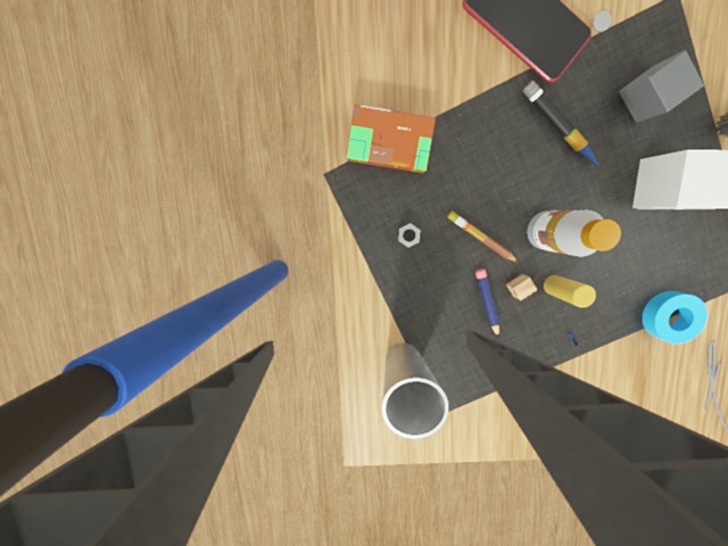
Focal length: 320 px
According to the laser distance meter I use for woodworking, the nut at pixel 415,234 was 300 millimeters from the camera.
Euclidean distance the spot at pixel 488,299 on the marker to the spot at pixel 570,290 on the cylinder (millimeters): 67
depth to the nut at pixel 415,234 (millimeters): 300
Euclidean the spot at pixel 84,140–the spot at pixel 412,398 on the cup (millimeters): 1188
